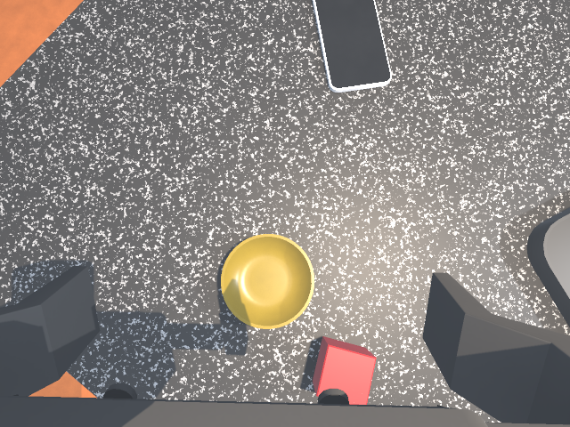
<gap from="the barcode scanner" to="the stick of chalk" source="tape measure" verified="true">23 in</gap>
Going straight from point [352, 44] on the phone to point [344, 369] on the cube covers 13.8 in.
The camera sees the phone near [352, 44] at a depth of 16 in.
